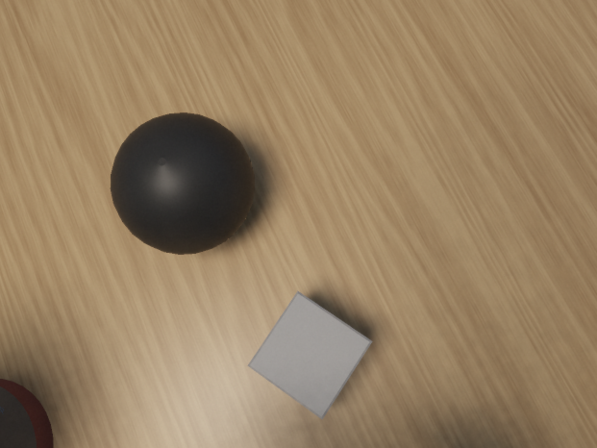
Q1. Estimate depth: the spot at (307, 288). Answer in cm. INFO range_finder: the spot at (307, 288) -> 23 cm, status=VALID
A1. 23 cm

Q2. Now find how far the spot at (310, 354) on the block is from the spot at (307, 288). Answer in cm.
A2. 4.2 cm

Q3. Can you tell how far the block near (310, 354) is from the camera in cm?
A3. 19.3 cm

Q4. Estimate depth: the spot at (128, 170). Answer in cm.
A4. 19.1 cm

